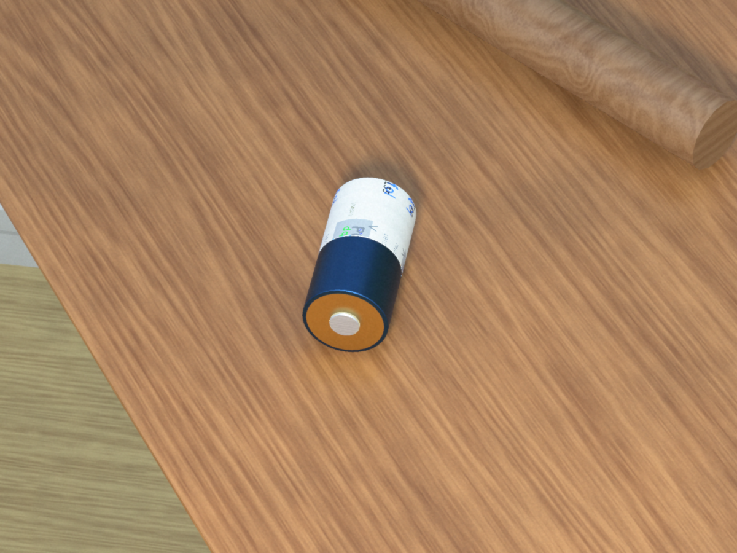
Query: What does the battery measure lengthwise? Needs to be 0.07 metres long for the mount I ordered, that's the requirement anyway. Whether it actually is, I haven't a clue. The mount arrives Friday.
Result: 0.056 metres.
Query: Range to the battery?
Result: 0.855 metres.
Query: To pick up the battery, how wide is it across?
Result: 0.026 metres.
